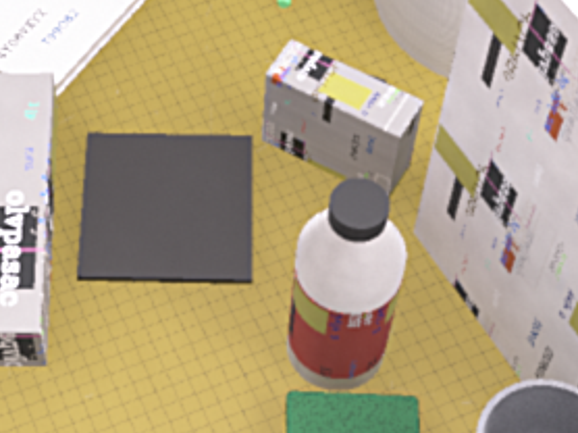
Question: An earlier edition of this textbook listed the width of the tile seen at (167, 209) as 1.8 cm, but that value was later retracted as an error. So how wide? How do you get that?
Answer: Distance from the camera ≈ 92.9 cm
Edge pixels: (81, 206), (253, 209)
Size in the image = √((253 - 81)² + (209 - 206)²) = 172 px
Focal length ≈ 1520 px
True size = distance from the camera · size in the image / focal length = 92.9 · 172 / 1520 = 10.5 cm
